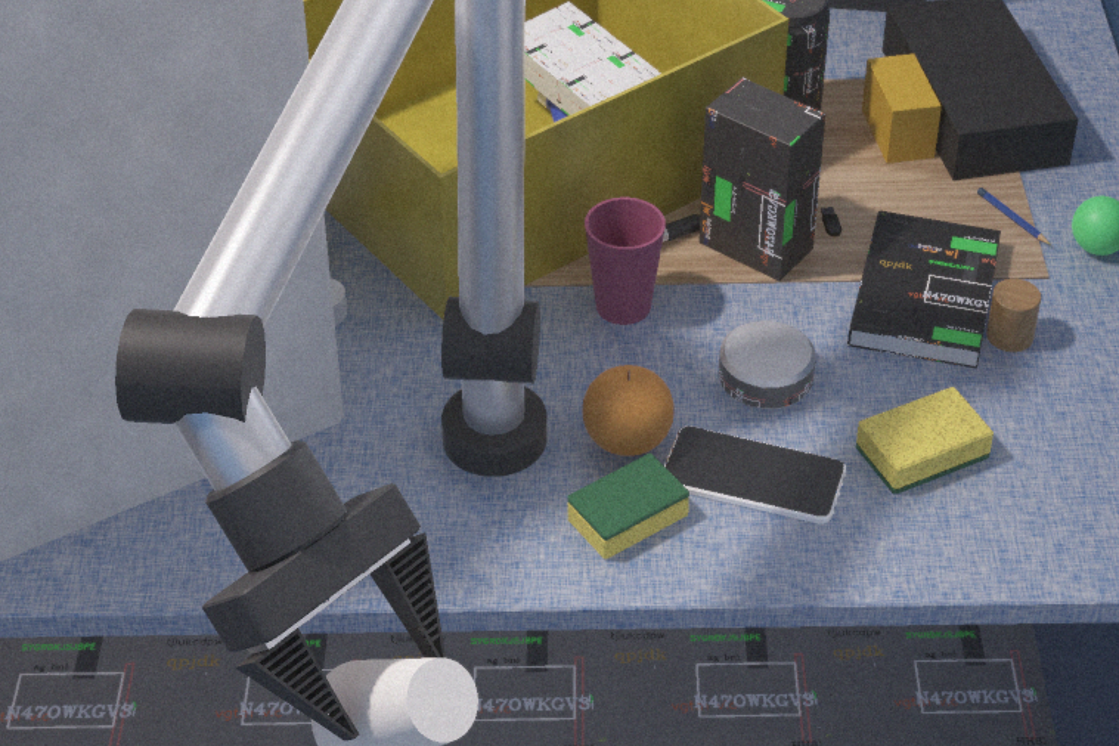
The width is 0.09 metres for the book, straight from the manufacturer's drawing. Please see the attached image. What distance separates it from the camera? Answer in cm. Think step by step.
Physical span ≈ 9.0 cm (as stated)
Opposite edges: (862, 277), (987, 299)
Span in pixels = √((987 − 862)² + (299 − 277)²) = 127 px
Focal length ≈ 2160 px
Distance = focal length × physical span ÷ span in pixels = 2160 × 9.0 ÷ 127 = 153.1 cm
